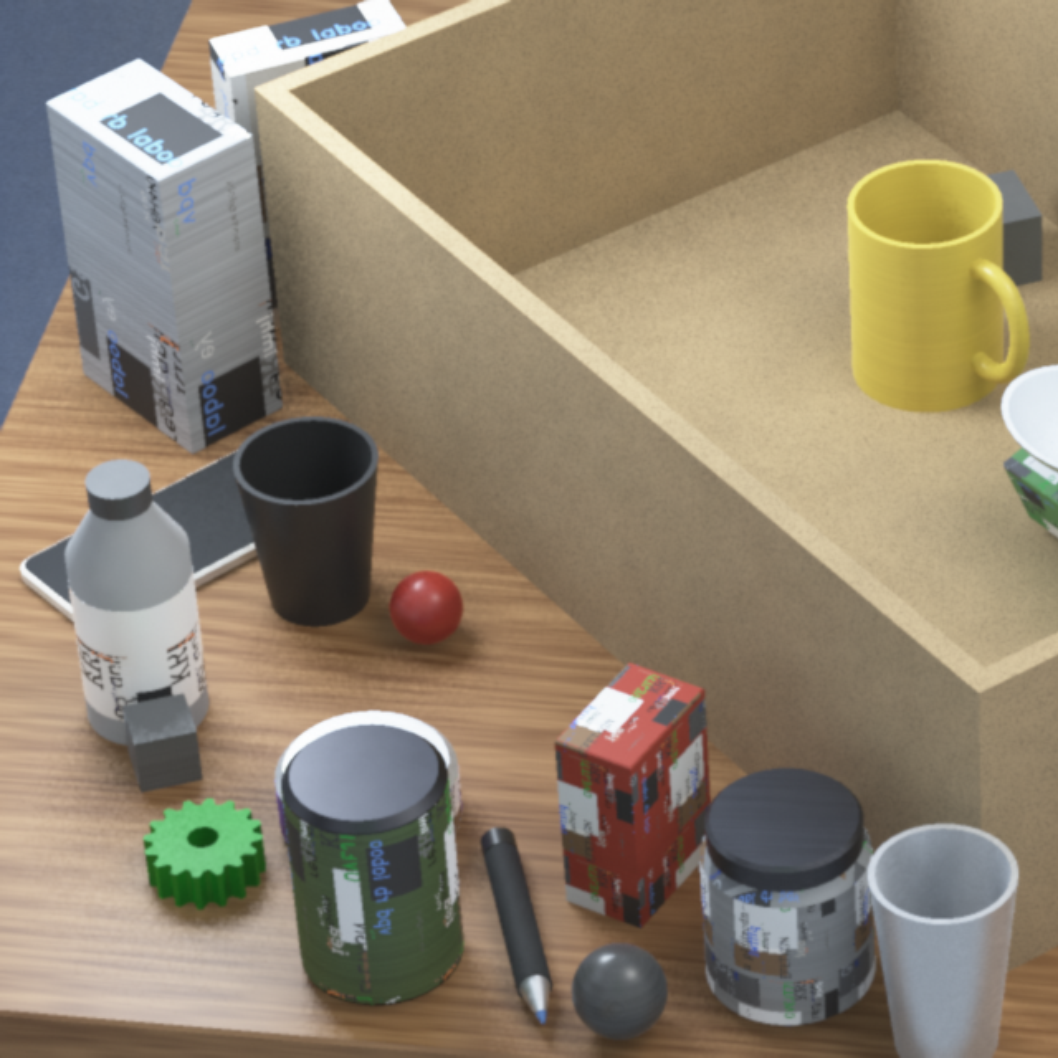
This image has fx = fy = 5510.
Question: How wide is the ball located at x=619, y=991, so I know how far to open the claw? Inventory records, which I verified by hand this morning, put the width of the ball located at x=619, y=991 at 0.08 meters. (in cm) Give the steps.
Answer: Real size ≈ 8.0 cm (from the question)
Answer: 8.0 cm
